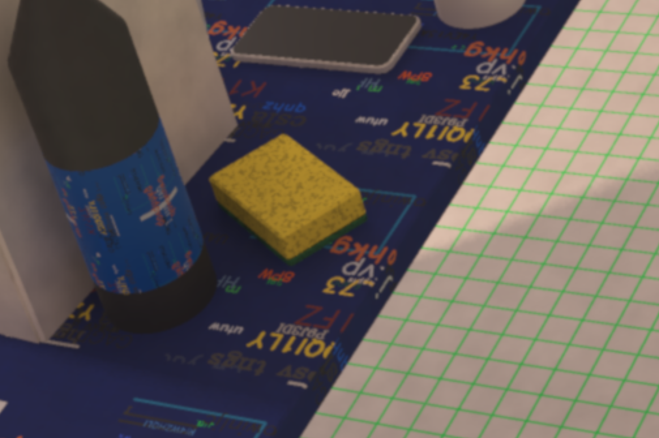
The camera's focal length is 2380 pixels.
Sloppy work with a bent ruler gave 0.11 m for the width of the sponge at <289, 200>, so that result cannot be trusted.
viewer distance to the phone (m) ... 1.99
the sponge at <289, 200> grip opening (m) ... 0.08
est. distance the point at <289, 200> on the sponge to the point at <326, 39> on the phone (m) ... 0.24
